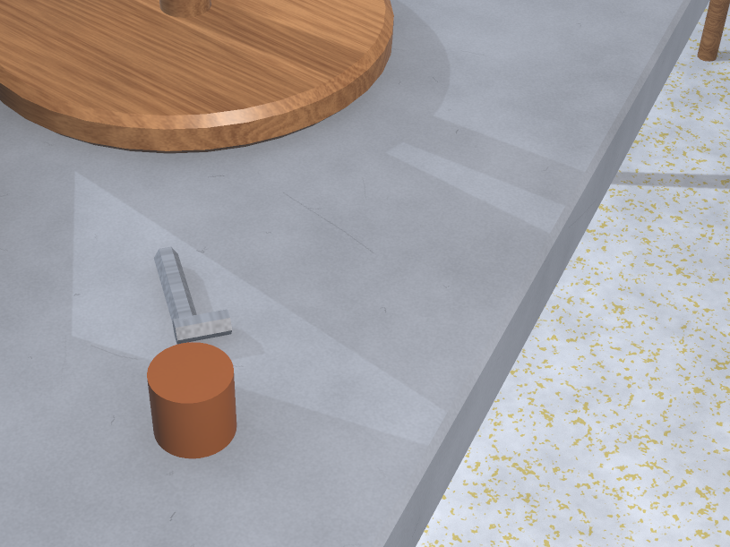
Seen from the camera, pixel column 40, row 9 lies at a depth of 0.42 m.
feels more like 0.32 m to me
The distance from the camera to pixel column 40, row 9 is 0.42 m.
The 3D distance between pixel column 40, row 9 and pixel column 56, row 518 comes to 0.21 m.
